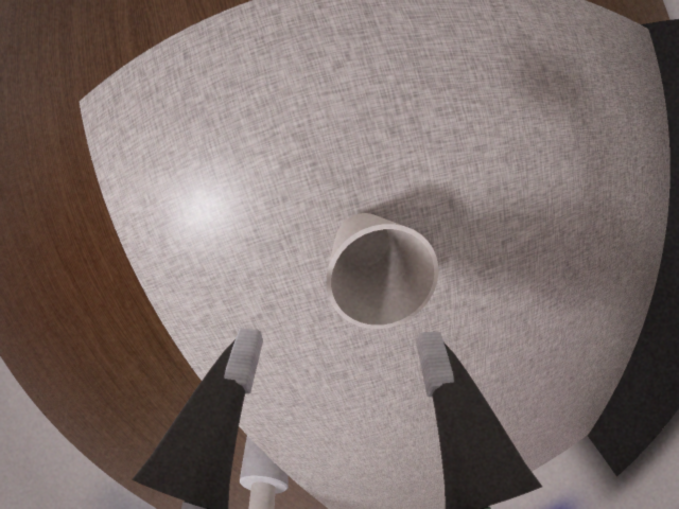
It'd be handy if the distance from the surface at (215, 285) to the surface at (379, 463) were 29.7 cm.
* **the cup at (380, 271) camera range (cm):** 23.4
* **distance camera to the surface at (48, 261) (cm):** 111.3
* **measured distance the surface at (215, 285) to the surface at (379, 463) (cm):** 41.1
